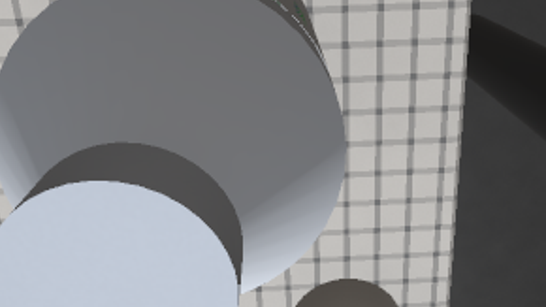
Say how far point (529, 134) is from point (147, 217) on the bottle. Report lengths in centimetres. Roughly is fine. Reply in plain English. Taking depth into account, point (147, 217) on the bottle and point (529, 134) are 116 cm apart.
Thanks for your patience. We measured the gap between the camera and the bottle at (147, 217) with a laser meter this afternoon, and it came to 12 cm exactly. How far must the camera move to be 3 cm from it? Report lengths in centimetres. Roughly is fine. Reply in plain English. That comes to 9 cm.
